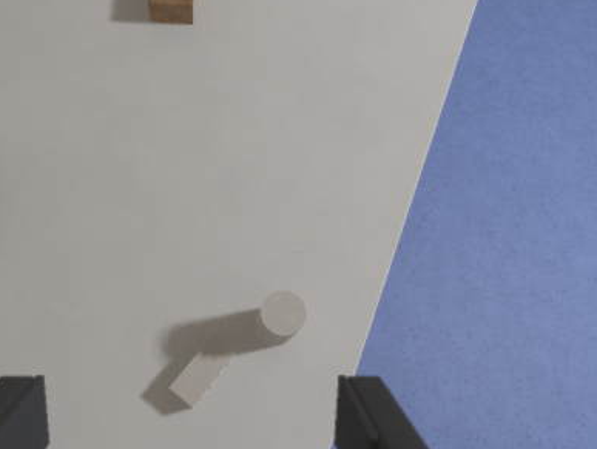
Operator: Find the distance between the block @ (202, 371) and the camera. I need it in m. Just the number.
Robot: 0.394
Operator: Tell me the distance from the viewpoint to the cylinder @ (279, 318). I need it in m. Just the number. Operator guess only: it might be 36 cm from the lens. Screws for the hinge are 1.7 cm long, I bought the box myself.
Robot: 0.387
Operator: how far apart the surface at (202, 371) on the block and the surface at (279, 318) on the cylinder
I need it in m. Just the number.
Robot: 0.081
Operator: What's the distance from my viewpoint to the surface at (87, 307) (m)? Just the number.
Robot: 0.411
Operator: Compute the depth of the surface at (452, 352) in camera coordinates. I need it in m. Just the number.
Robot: 1.383
